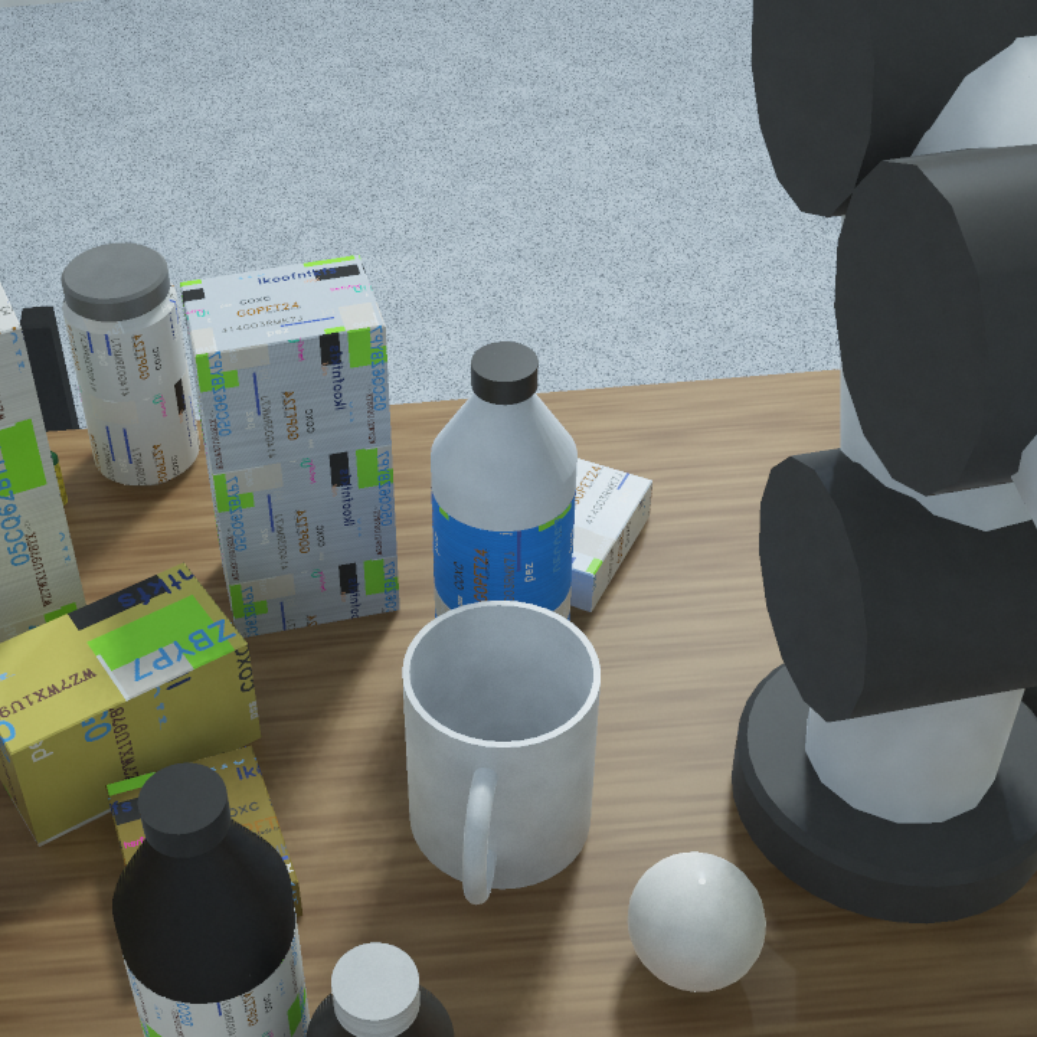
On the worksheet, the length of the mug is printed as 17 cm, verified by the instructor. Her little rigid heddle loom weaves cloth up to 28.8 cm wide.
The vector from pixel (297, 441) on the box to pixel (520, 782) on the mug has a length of 26.3 cm.
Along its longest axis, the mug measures 17 cm.
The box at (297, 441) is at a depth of 102.6 cm.
